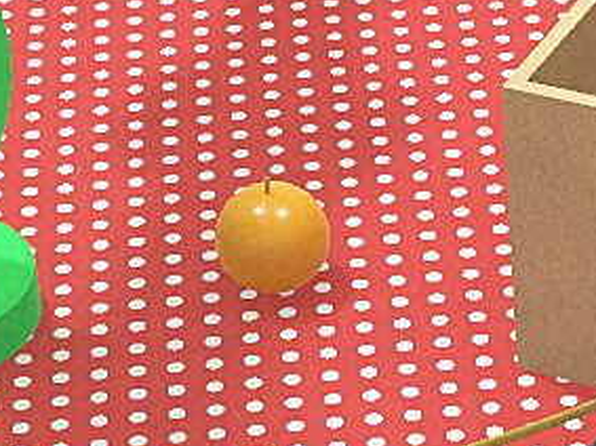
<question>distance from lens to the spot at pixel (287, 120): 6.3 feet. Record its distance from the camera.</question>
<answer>No need to estimate: it's 6.3 feet.</answer>
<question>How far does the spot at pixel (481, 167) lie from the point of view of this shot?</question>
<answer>Depth: 6.1 feet.</answer>
